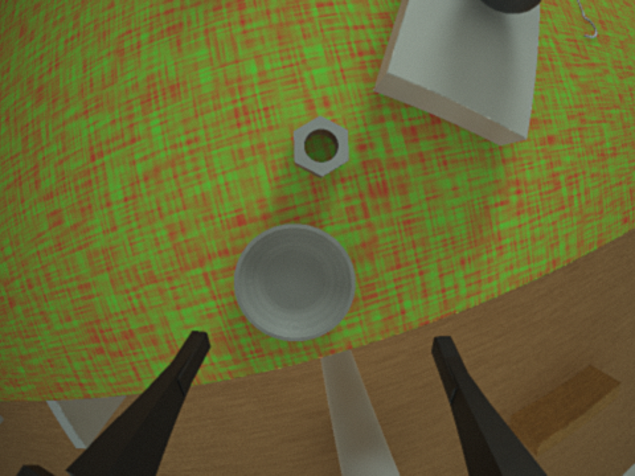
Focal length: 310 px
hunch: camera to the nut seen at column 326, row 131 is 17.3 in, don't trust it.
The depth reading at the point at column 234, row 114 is 9 in.
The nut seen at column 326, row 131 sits 8.7 in from the camera.
